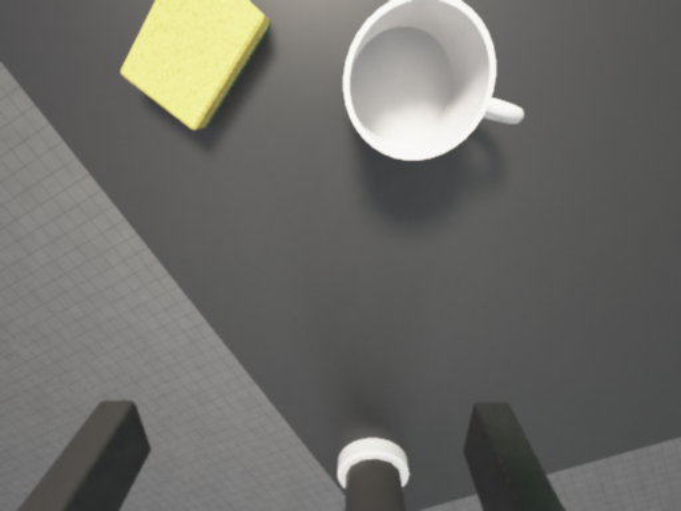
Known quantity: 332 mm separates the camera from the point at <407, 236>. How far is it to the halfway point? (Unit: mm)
166 mm.
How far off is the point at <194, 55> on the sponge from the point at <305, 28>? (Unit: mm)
Approx. 83 mm.
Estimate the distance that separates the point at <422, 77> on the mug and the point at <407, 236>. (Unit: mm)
Approx. 133 mm.
